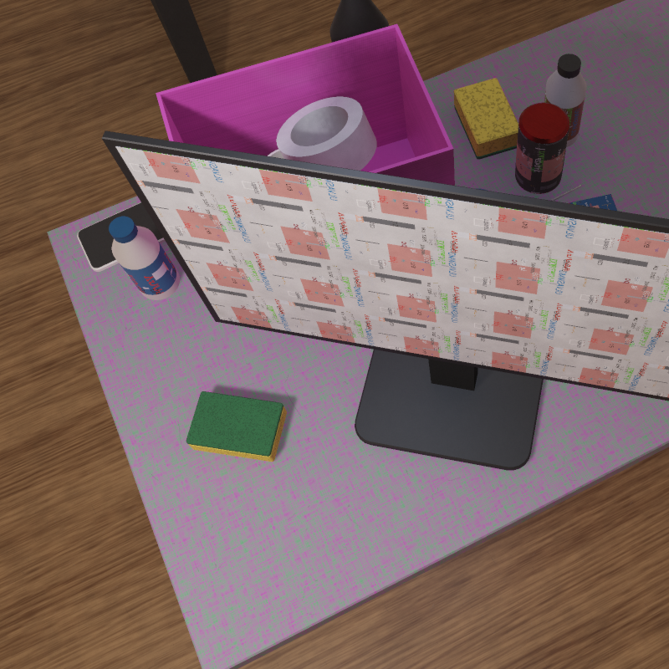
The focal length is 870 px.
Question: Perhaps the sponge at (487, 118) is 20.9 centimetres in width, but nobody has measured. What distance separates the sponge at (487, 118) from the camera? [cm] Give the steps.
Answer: Physical size ≈ 7.4 cm
Edge pixels: (463, 128), (510, 108)
Apparent size = √((510 − 463)² + (128 − 108)²) = 51 px
Distance = focal length × physical size / apparent size = 870 × 7.4 / 51 = 126.2 cm
